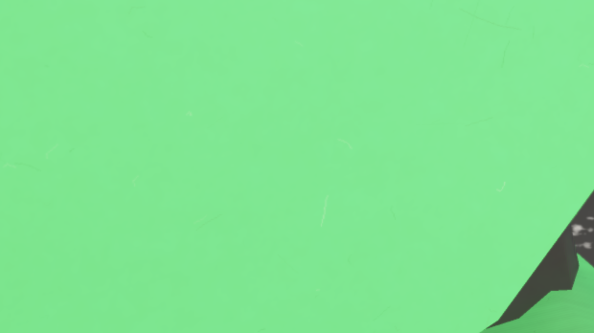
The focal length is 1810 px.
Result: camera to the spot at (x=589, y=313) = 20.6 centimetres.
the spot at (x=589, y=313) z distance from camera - 20.6 centimetres
